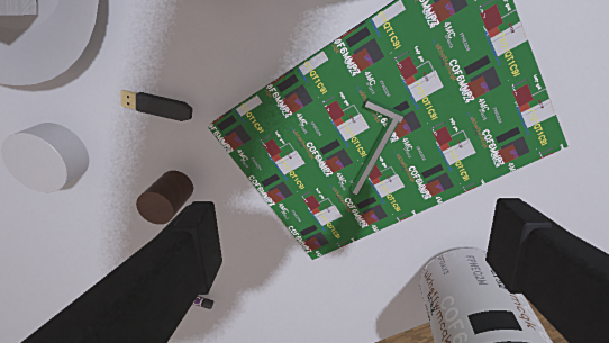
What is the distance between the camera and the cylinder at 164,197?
0.244 m

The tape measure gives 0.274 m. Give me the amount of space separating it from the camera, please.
0.274 m

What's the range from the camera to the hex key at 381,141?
0.247 m

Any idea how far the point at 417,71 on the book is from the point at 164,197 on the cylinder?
0.22 m

